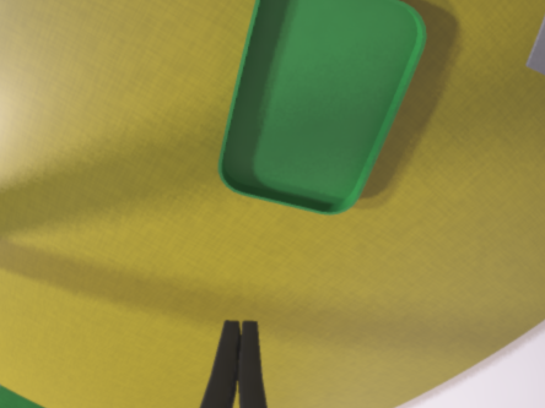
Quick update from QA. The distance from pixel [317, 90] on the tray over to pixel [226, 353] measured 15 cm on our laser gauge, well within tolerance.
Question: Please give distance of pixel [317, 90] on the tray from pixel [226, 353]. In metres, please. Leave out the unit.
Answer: 0.15

